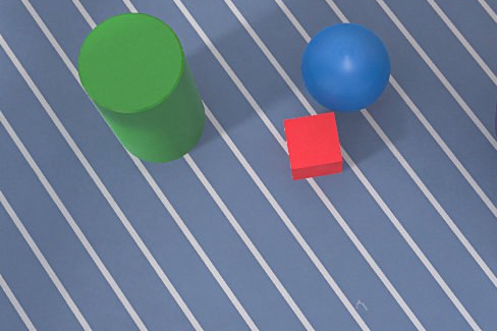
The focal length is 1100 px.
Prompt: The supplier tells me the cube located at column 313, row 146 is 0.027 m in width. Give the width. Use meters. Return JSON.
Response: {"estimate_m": 0.027}

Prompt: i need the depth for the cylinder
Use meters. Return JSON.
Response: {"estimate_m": 0.528}

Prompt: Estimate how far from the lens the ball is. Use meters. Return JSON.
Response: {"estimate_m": 0.588}

